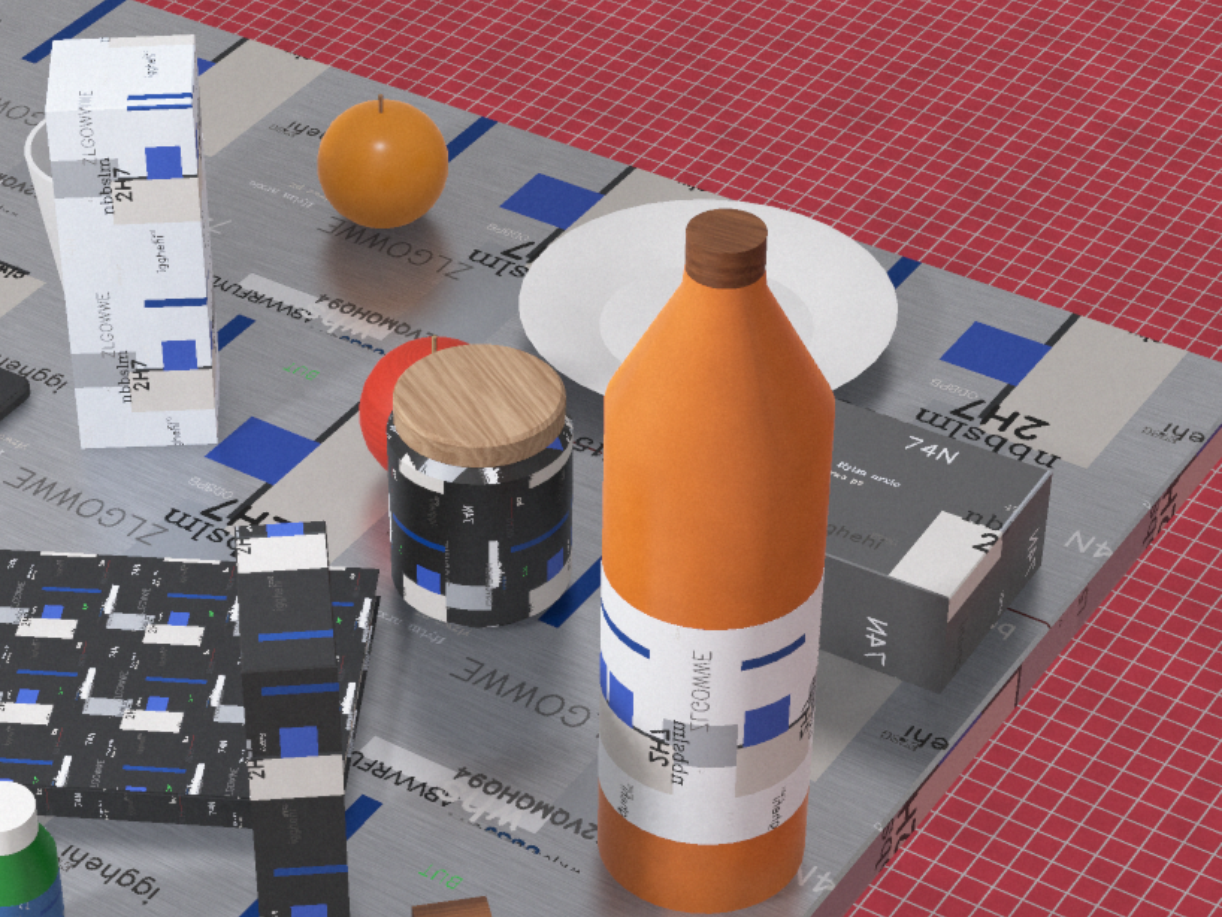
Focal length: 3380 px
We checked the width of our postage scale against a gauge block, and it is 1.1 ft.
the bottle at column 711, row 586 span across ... 0.3 ft
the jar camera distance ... 4.9 ft
